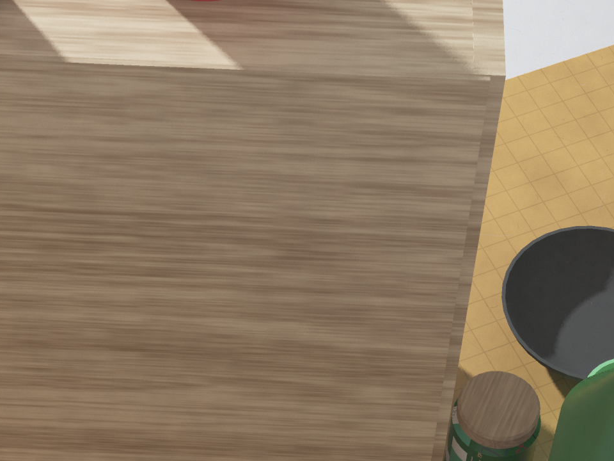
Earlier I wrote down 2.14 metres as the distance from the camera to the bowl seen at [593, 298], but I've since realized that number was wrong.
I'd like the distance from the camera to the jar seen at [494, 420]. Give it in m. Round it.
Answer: ~1.45 metres
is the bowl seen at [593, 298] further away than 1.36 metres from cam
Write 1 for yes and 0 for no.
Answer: 1
